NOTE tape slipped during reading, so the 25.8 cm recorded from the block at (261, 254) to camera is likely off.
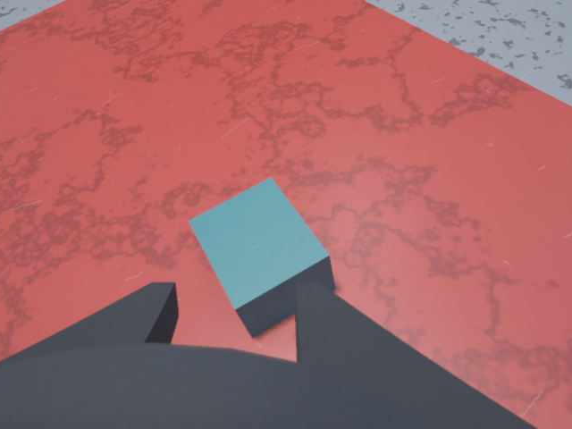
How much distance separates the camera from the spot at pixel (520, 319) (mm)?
I'd say 138 millimetres.
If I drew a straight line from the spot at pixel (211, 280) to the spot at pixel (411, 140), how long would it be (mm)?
I'd say 98 millimetres.
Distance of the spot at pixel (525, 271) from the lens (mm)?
Roughly 146 millimetres from the viewpoint.
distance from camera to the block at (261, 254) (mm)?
That's 141 millimetres.
